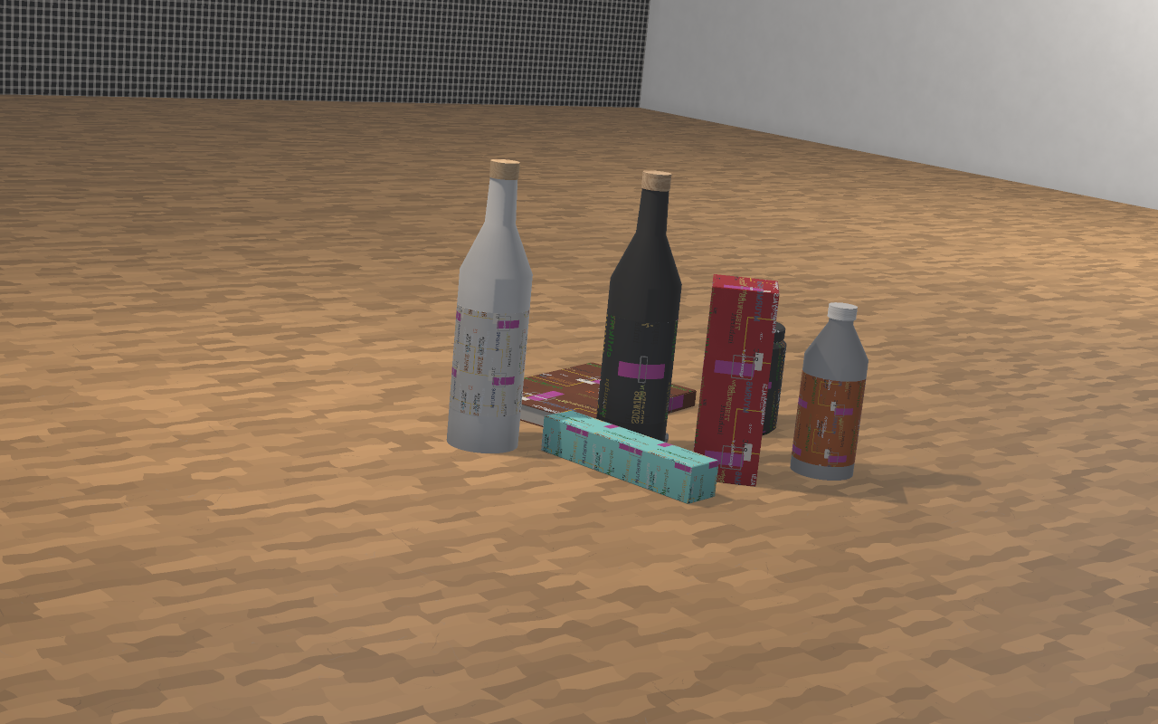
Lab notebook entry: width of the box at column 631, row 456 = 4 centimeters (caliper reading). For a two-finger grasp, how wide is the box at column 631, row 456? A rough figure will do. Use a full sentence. The true width of the box at column 631, row 456 is 4 centimeters.
